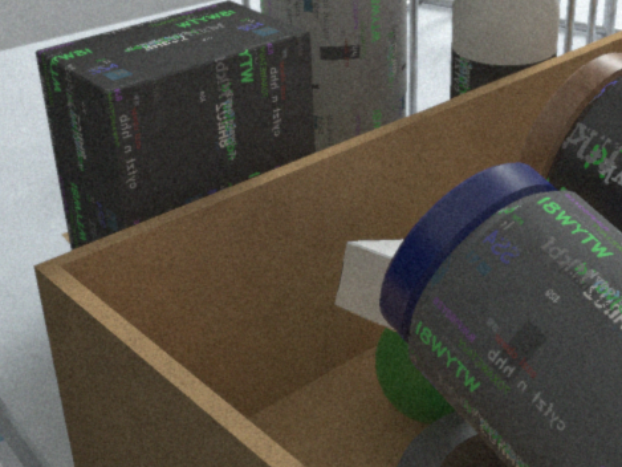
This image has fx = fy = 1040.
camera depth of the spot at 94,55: 43.6 centimetres
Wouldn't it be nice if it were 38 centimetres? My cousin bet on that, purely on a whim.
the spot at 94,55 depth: 43.6 centimetres
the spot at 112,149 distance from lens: 41.6 centimetres
